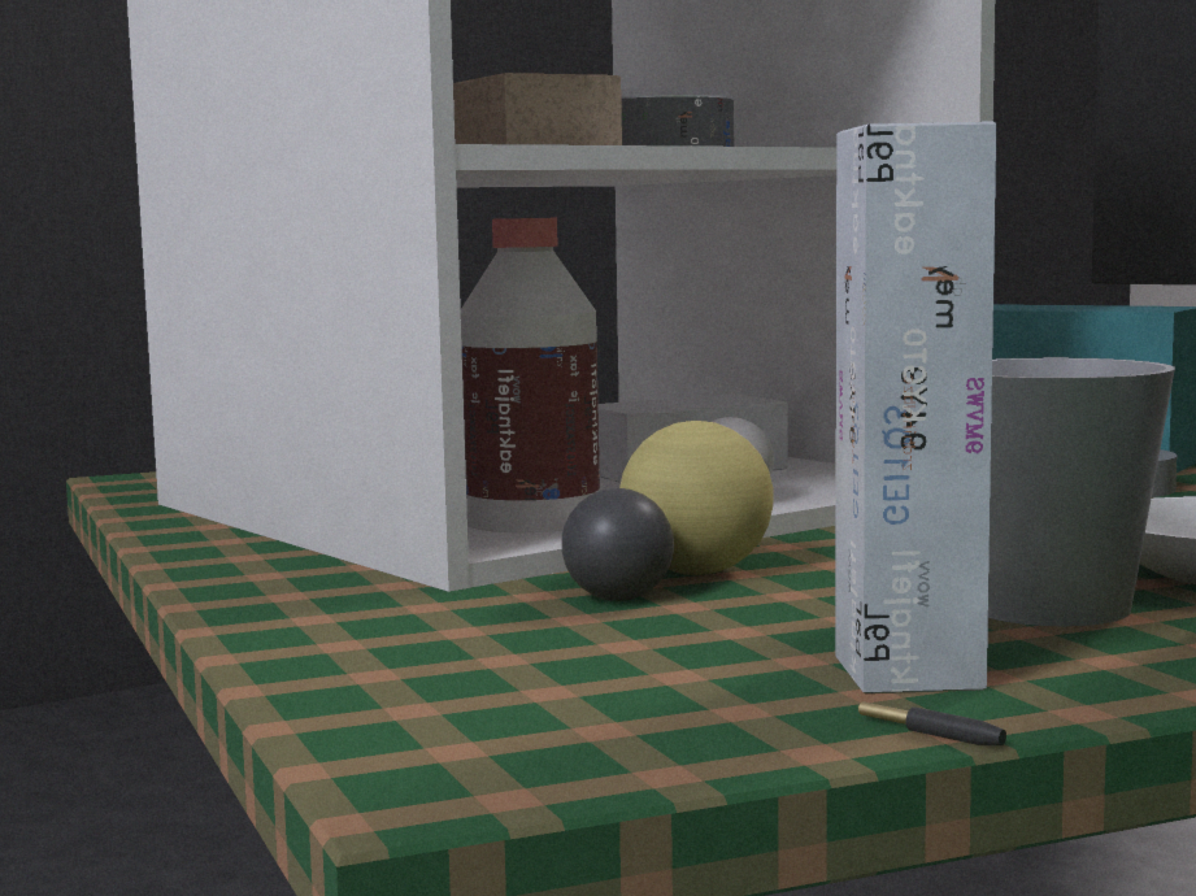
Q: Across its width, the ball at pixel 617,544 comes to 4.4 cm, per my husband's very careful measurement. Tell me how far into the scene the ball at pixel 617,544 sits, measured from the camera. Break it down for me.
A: True size ≈ 4.4 cm (as stated)
Edge pixels: (561, 544), (673, 544)
Size in the image = 673 − 561 = 112 px
Focal length ≈ 1710 px
Distance from the camera = focal length × true size ÷ size in the image = 1710 × 4.4 ÷ 112 = 67.2 cm
